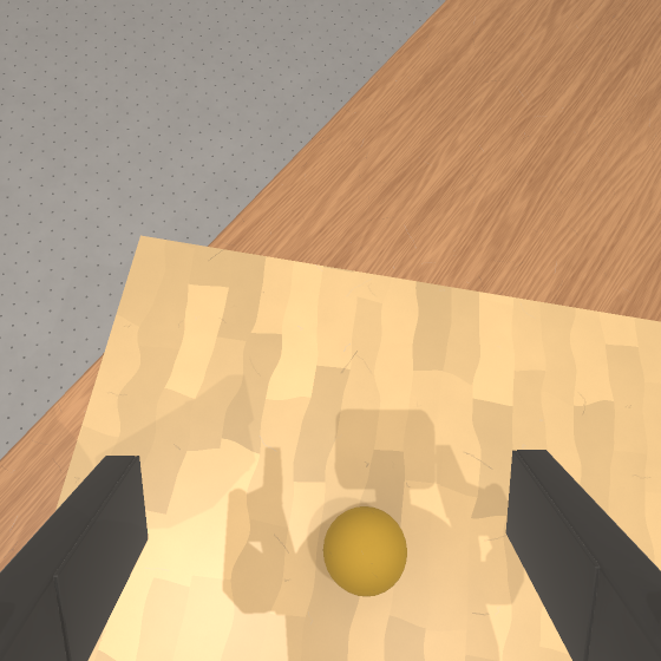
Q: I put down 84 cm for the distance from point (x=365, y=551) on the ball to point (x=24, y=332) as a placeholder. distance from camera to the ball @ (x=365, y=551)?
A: 27.3 cm
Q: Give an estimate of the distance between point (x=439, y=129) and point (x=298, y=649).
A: 36.6 cm
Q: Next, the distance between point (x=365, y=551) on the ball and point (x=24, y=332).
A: 107.2 cm
